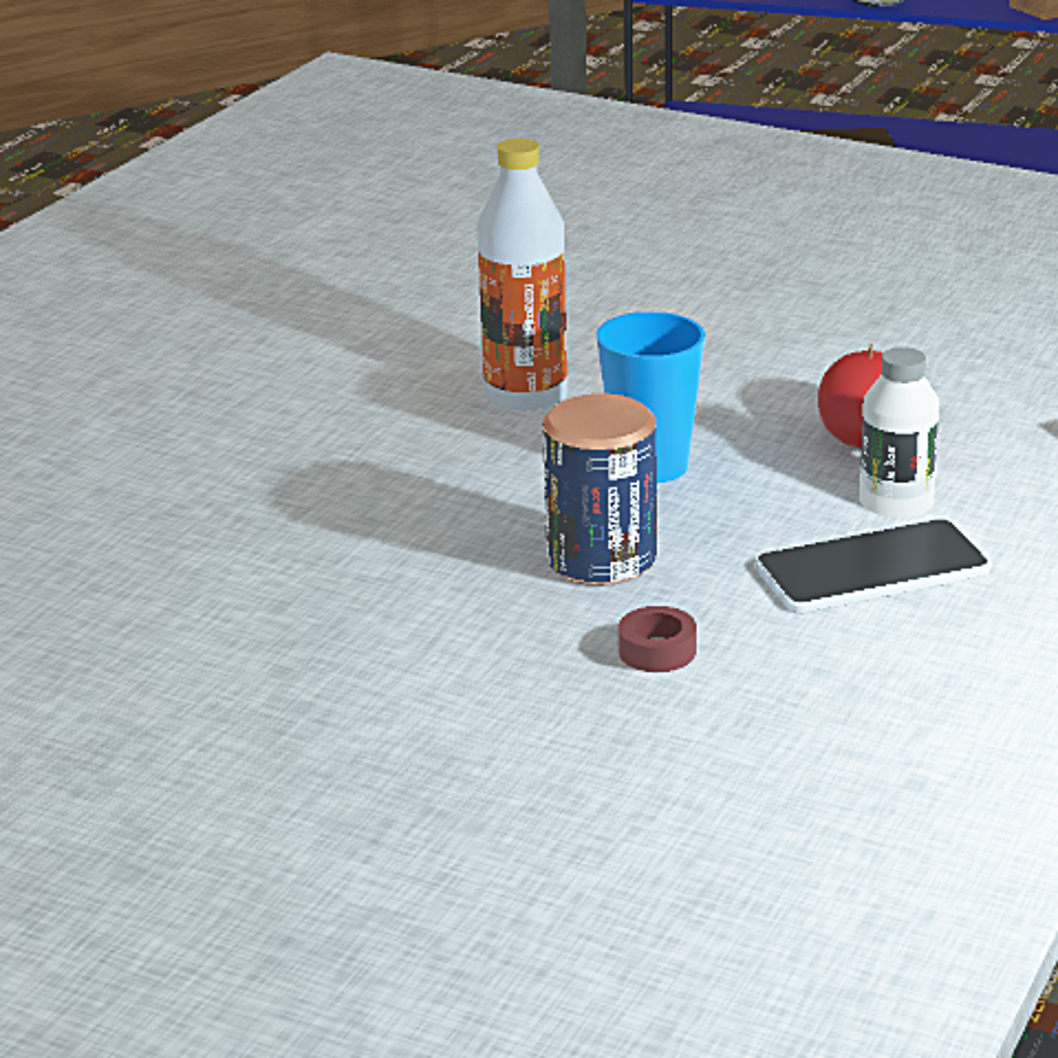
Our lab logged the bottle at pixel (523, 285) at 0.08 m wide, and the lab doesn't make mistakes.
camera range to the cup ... 2.19 m
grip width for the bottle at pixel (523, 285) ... 0.08 m
